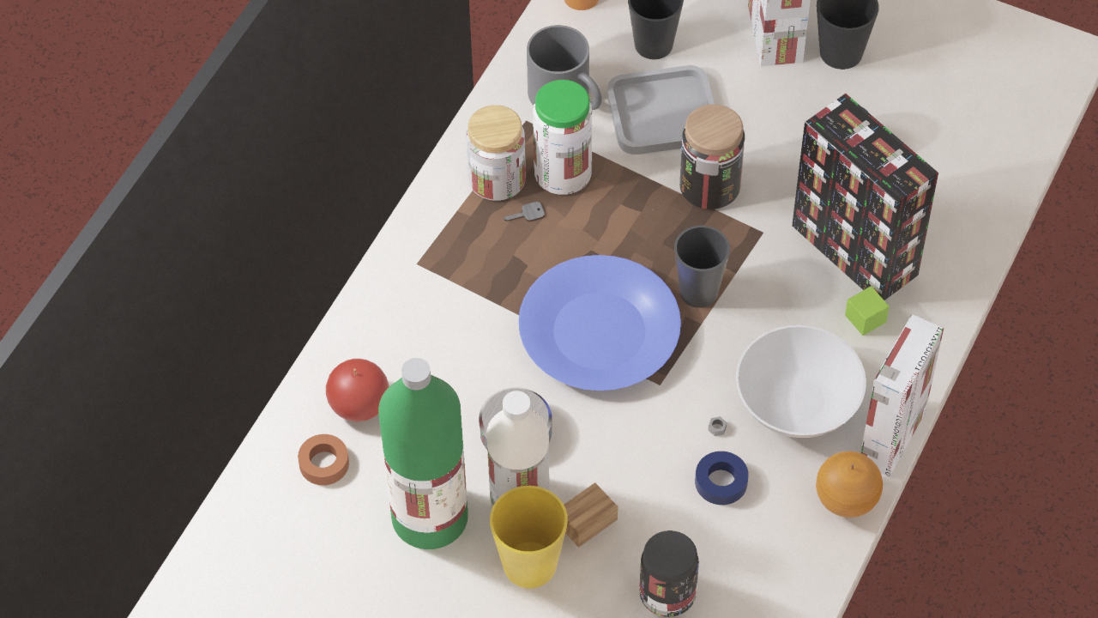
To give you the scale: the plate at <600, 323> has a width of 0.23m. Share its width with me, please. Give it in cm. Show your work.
Physical size ~ 23.0 cm (your figure)
No estimate is needed, so the answer is 23.0 cm.
